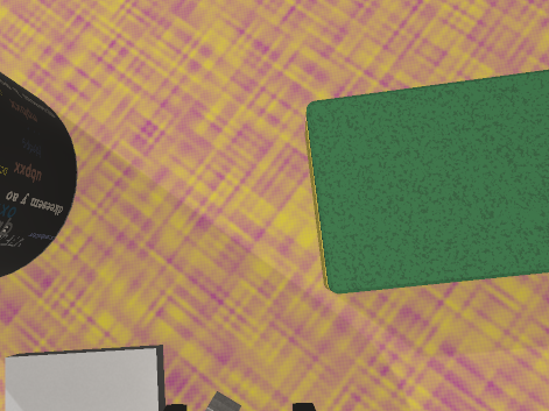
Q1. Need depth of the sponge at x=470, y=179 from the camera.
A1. around 13.7 centimetres

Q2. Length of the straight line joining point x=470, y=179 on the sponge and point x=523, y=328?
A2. around 5.8 centimetres

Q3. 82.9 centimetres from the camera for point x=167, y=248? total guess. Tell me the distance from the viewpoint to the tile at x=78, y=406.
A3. around 15.2 centimetres

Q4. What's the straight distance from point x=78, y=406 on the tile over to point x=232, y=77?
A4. around 12.6 centimetres

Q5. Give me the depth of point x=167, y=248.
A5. around 16.7 centimetres

